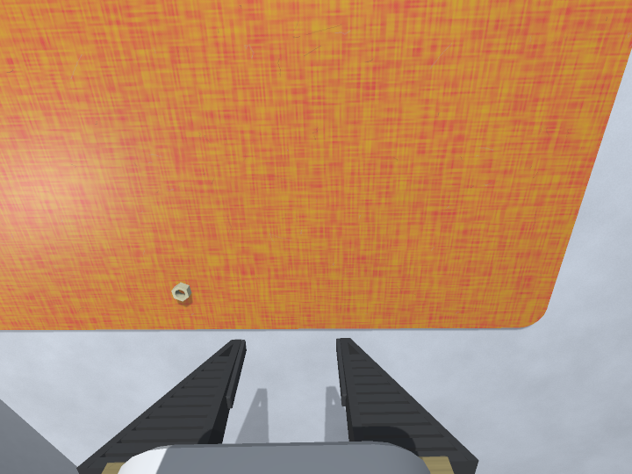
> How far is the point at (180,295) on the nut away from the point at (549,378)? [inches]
Approx. 10.3 inches.
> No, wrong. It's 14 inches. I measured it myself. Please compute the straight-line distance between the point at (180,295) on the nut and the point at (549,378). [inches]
14 inches.
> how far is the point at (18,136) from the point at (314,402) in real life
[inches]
Approx. 13.3 inches.
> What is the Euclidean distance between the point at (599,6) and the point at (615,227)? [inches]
Approx. 6.1 inches.
